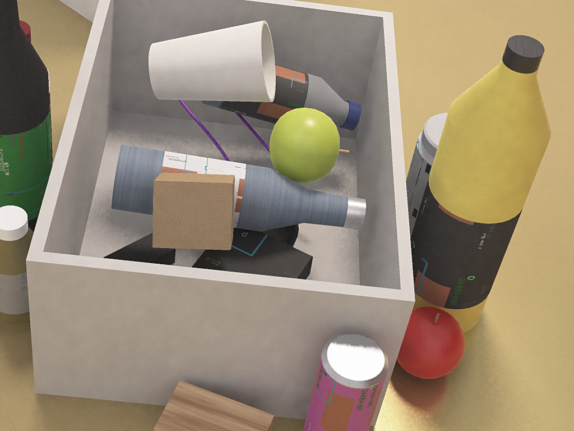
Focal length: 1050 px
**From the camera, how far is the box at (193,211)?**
The box at (193,211) sits about 0.889 m away.

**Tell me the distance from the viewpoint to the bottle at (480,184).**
Maybe 0.886 m.

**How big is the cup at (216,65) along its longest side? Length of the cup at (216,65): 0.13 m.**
0.13 m end to end.

